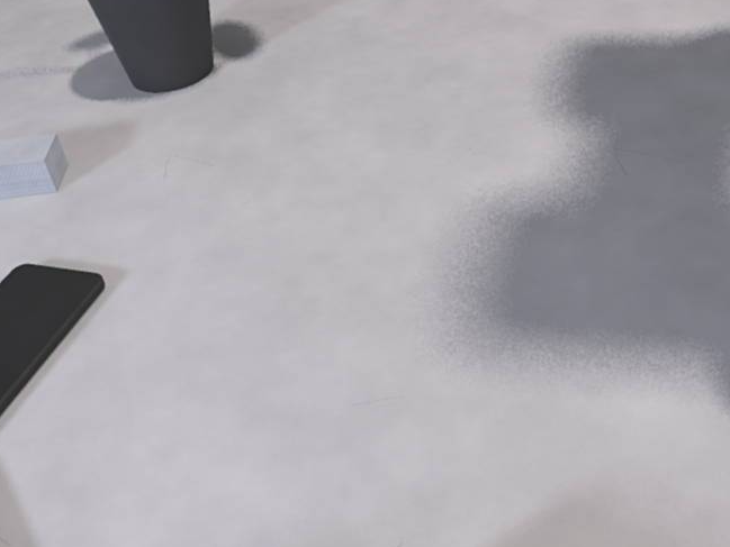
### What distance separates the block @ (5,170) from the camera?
683 millimeters

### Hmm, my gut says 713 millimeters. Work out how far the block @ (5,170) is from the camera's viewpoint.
683 millimeters

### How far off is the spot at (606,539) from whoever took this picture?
409 millimeters

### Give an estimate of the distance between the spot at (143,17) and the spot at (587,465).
514 millimeters

